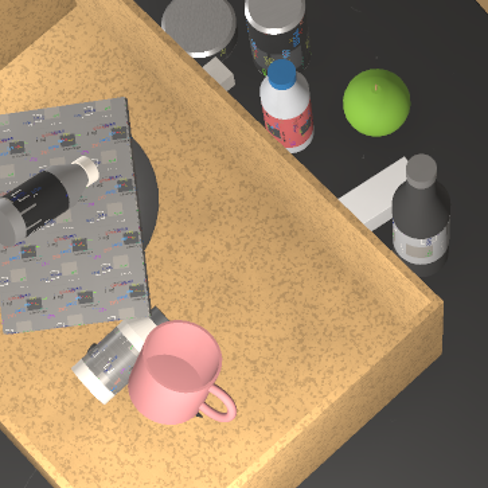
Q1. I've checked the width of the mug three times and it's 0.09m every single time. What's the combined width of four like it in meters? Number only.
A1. 0.36

